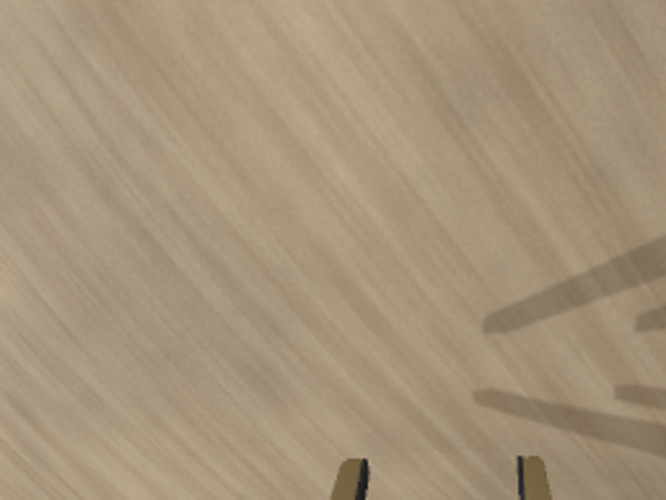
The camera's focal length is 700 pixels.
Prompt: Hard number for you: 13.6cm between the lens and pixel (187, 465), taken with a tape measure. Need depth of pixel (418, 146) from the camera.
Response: 9.6cm

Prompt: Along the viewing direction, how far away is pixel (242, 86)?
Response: 9.8cm

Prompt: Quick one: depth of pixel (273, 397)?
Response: 12.2cm

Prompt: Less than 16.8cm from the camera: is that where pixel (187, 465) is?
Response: Yes

